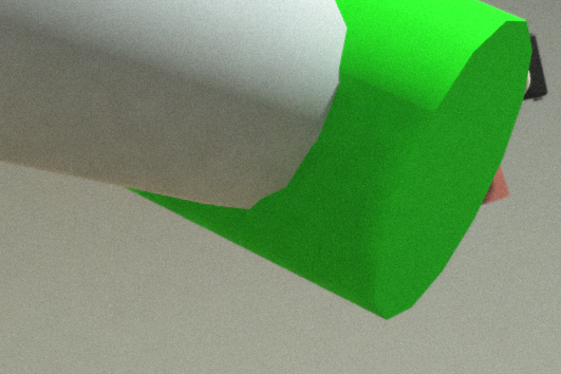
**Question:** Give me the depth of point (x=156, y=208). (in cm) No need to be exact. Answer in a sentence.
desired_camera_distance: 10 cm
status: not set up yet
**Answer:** Along the camera's viewing axis, point (x=156, y=208) is 225 cm out.

